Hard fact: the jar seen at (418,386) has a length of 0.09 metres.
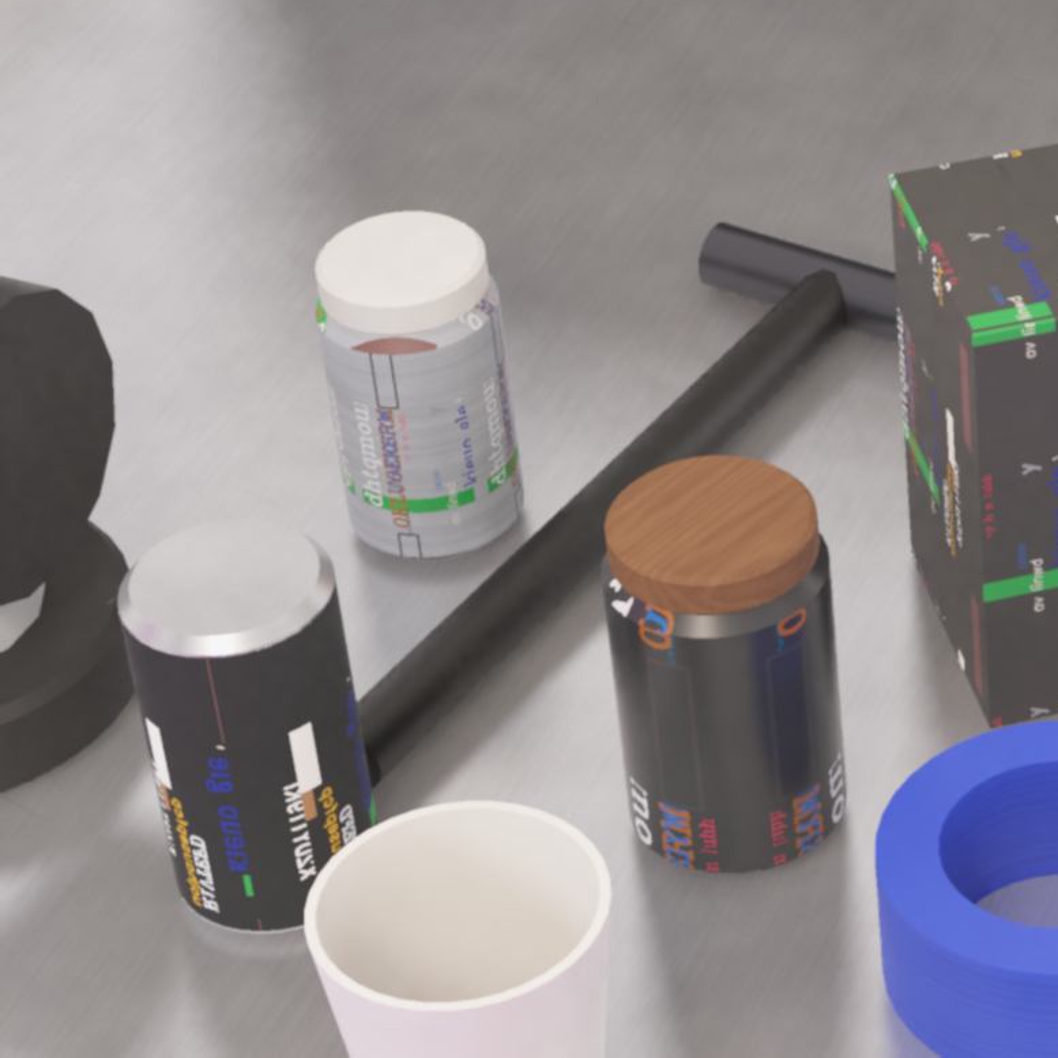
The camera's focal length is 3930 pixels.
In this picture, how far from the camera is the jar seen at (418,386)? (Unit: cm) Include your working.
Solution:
Real size = 9.0 cm (given)
Edges: (391, 214), (448, 557)
Size in pixels = √((448 - 391)² + (557 - 214)²) = 348 px
Distance = focal length · real size / size in pixels = 3930 · 9.0 / 348 = 101.6 cm
